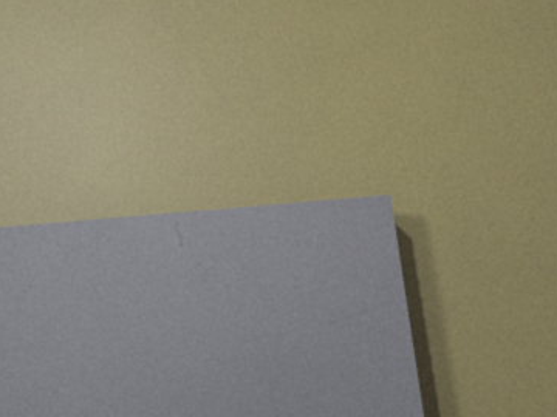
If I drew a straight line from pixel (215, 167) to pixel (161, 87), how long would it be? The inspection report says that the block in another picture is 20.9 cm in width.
~2 cm
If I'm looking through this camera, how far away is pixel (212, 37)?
~11.6 cm
